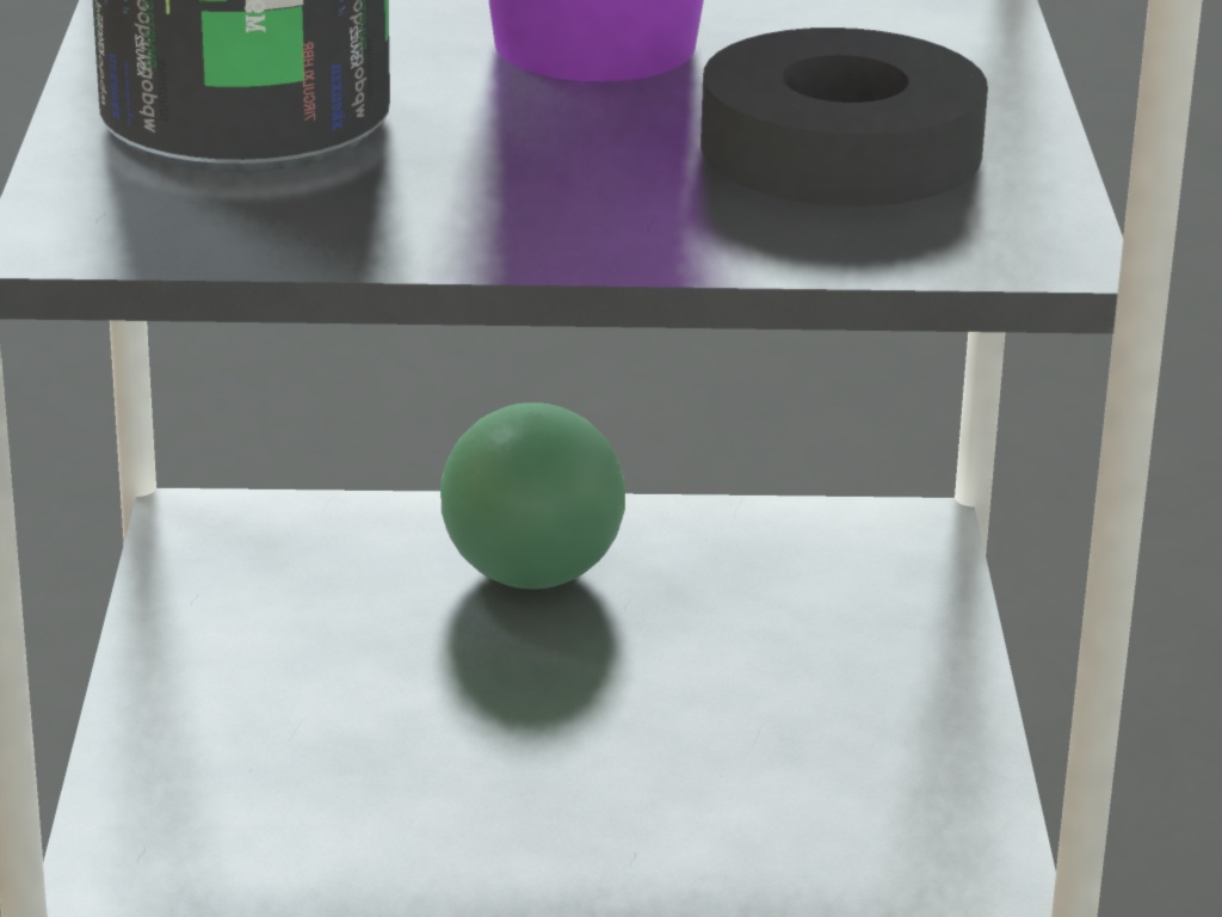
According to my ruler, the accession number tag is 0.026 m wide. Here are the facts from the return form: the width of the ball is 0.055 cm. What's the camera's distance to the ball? 0.935 m.
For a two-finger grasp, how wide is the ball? About 0.055 m, going by the photo. Is 0.055 cm a typo?
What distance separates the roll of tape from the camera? 0.77 m.
